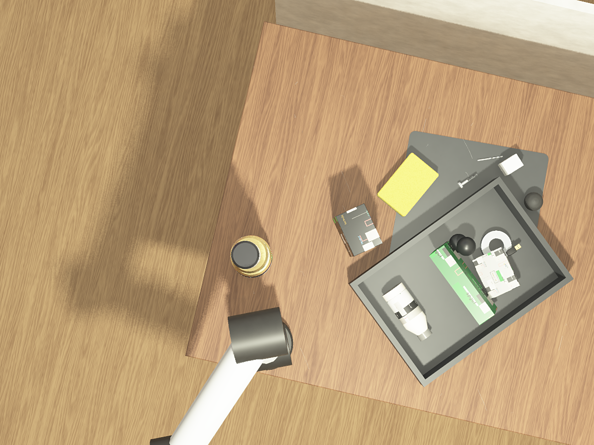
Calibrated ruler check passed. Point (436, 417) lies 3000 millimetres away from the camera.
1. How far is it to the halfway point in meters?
1.5
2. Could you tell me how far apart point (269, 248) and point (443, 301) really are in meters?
0.34
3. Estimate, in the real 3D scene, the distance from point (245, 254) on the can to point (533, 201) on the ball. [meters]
0.58
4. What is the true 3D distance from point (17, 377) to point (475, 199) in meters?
1.35
